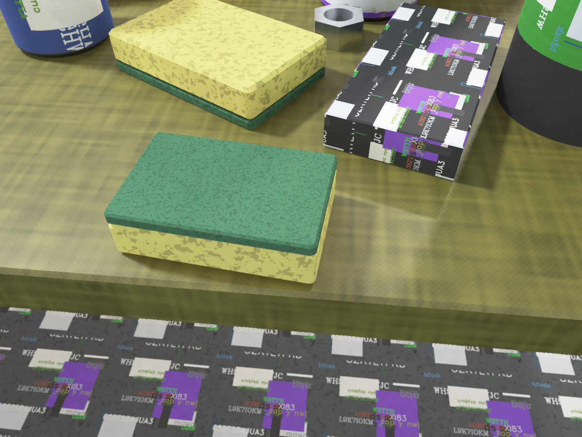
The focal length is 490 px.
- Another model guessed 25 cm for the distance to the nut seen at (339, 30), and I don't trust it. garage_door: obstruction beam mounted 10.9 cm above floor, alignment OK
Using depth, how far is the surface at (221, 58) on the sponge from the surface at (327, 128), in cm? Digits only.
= 7.5
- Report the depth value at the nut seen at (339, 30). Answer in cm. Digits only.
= 31.8
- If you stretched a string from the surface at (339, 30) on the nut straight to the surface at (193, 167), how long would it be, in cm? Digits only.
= 16.3
